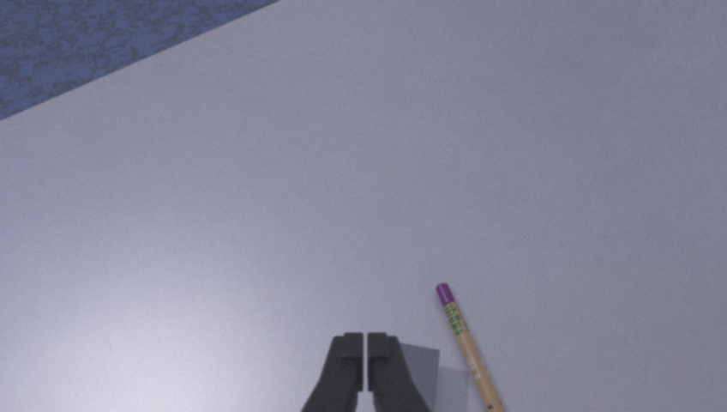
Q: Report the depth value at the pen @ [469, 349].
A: Looks like 247 millimeters.
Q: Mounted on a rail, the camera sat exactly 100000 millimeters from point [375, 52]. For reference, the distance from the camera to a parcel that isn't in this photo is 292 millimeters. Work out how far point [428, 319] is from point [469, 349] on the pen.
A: They're about 32 millimeters apart.
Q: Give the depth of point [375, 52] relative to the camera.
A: About 444 millimeters, going by the photo. Is 100000 millimeters a typo?
